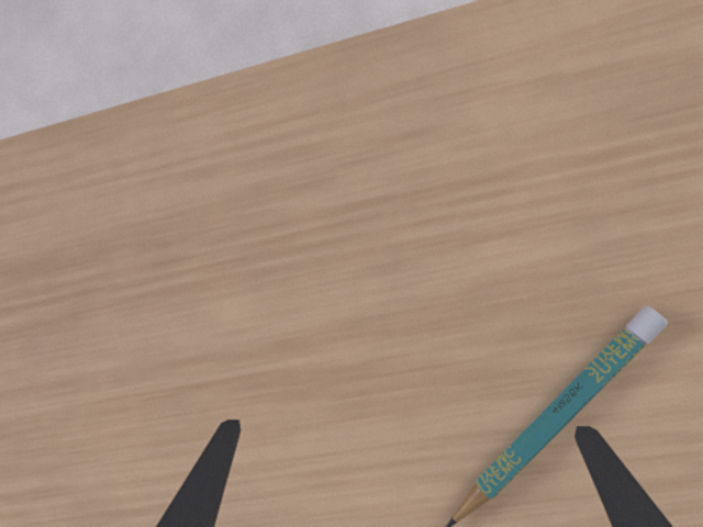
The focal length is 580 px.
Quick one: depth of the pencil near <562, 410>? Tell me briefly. Depth: 221 mm.
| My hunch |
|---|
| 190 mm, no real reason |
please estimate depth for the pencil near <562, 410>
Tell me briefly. About 221 mm.
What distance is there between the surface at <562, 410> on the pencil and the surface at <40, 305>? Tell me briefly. Somewhere around 236 mm.
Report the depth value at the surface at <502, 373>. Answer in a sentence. It's about 234 mm away.
